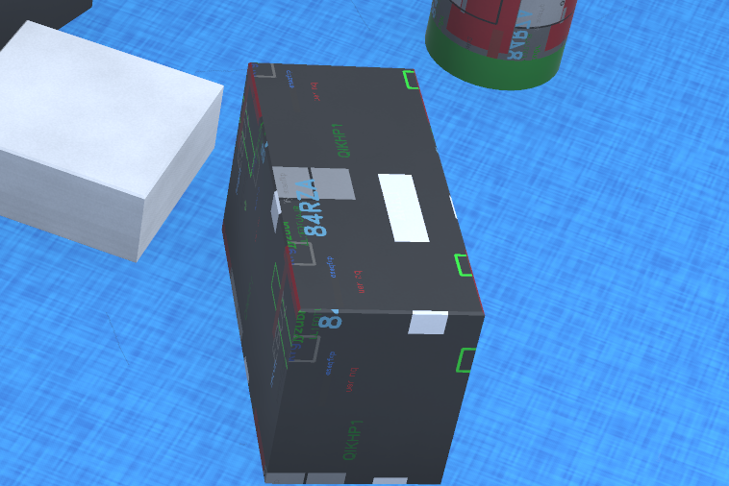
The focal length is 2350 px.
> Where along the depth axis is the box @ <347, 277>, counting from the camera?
73.1 centimeters
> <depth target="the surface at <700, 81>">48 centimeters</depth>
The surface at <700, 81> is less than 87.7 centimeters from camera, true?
Yes
